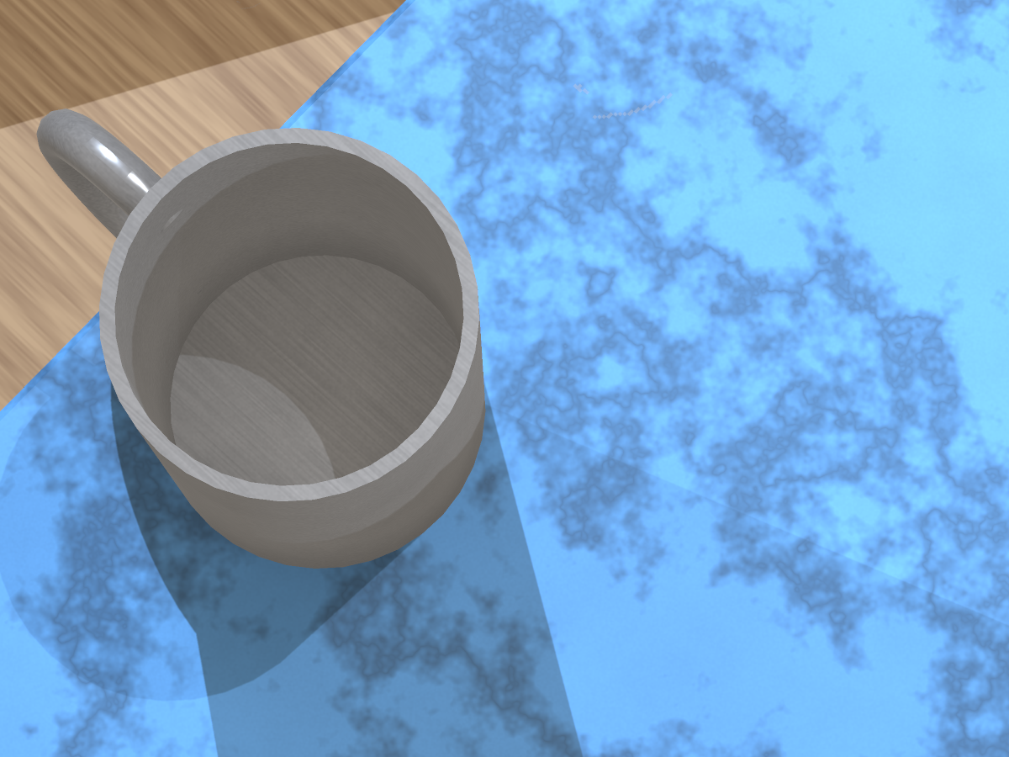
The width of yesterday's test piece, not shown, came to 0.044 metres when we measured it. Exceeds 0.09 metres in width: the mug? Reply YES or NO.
NO
